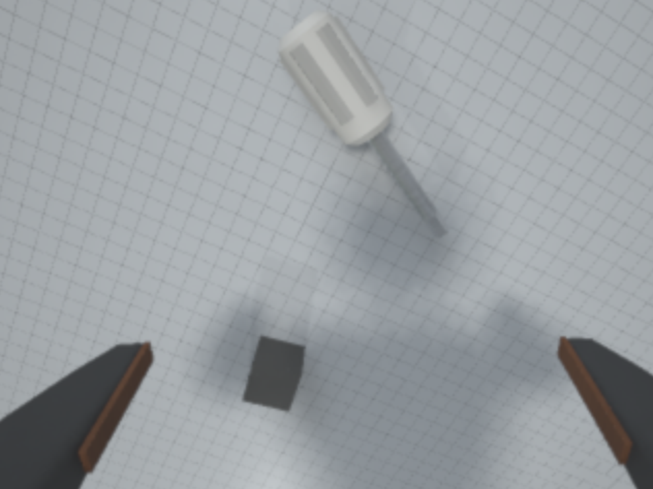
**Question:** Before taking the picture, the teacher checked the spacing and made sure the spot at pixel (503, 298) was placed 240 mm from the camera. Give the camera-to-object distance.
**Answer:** That's given as 240 mm.

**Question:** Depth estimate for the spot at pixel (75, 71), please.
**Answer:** The depth is 208 mm.

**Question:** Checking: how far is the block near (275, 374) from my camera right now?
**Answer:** 235 mm.

